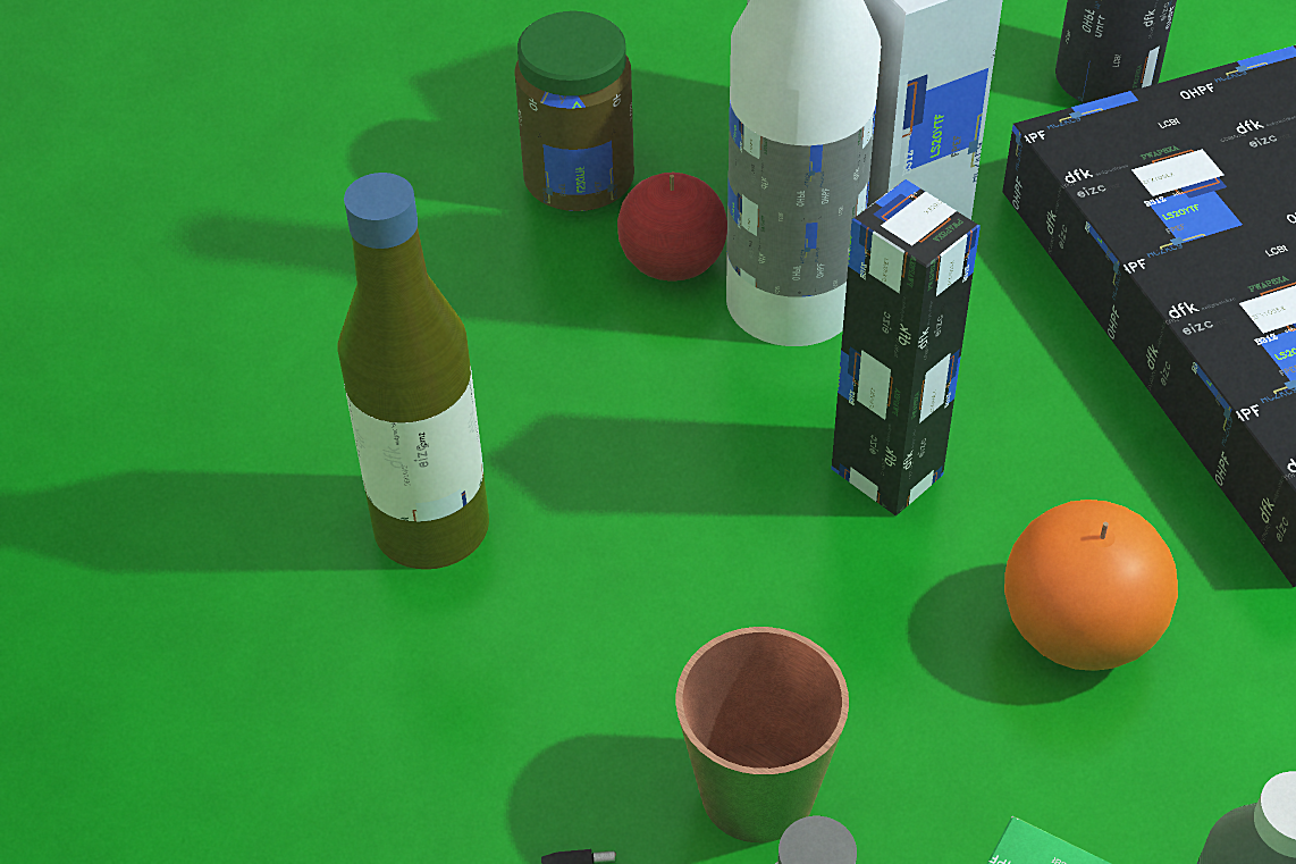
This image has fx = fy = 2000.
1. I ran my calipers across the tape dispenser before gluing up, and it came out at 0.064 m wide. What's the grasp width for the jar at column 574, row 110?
0.064 m
